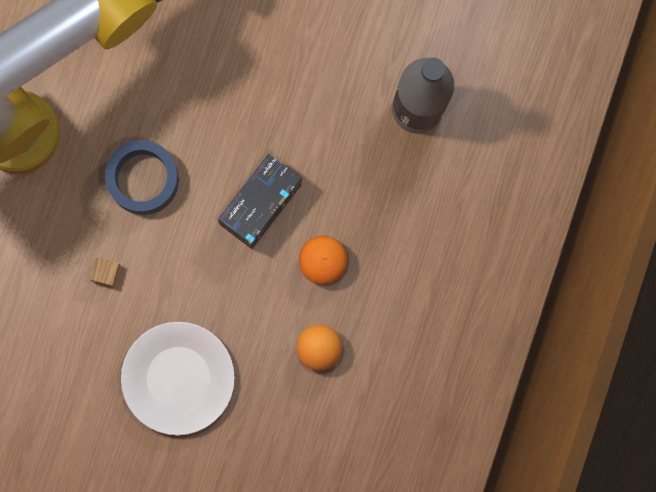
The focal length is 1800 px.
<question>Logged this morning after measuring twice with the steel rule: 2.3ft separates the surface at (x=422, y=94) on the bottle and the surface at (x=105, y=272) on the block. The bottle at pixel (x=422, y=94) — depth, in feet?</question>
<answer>10.5ft.</answer>
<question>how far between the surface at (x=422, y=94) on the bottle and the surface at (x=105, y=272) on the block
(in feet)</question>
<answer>That's given as 2.3ft.</answer>
